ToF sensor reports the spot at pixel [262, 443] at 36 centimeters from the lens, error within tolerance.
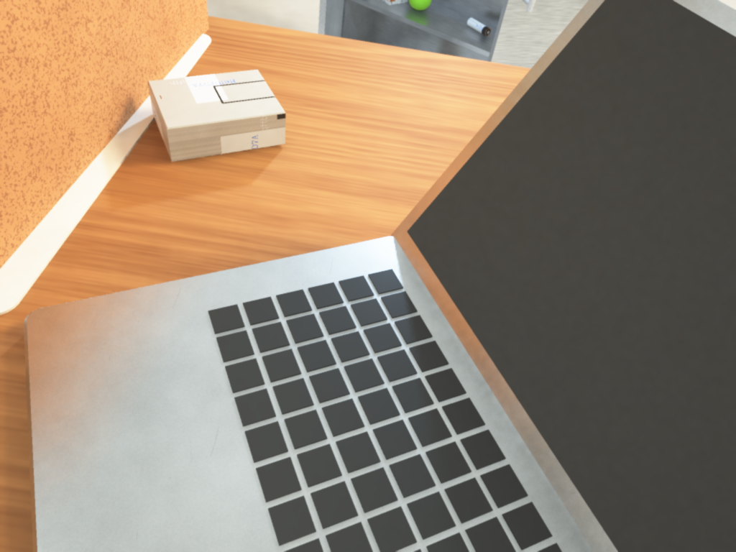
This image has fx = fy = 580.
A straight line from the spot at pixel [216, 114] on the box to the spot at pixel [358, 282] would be 24 centimeters long.
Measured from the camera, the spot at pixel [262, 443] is 36 centimeters away.
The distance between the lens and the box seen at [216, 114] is 56 centimeters.
